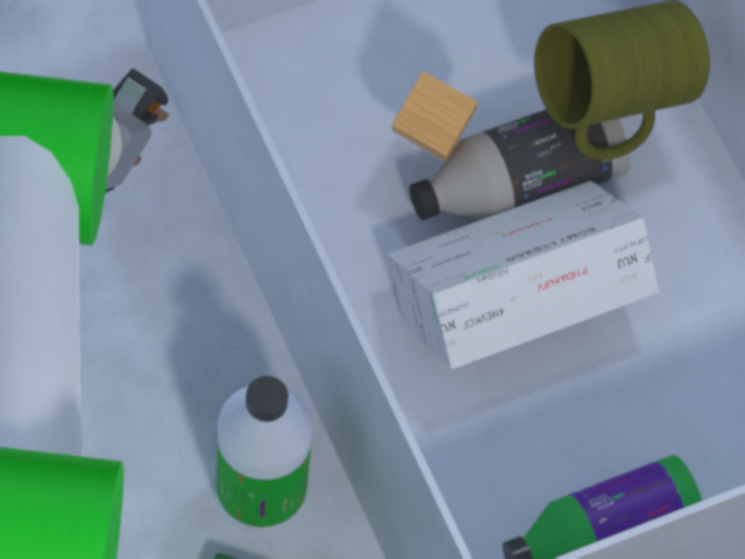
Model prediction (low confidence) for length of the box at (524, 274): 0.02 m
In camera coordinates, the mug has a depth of 2.35 m.
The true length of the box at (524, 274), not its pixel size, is 0.2 m.
